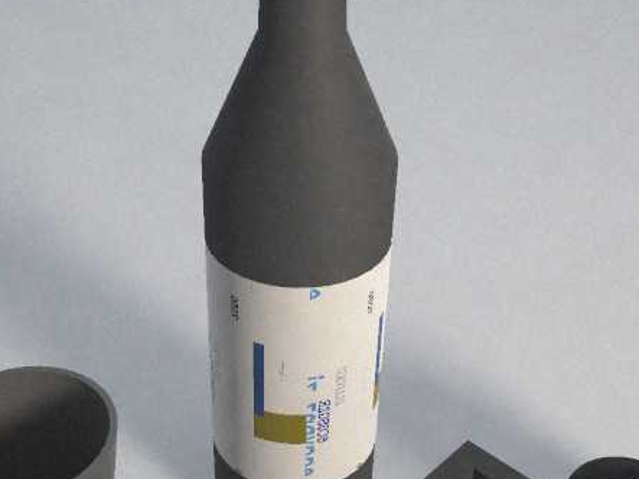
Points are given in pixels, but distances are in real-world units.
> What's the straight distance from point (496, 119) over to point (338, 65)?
48.9 centimeters
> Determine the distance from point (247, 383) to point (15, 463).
11.4 centimeters
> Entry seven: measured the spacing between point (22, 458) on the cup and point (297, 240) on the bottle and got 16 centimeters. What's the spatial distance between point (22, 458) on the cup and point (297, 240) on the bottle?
16 centimeters
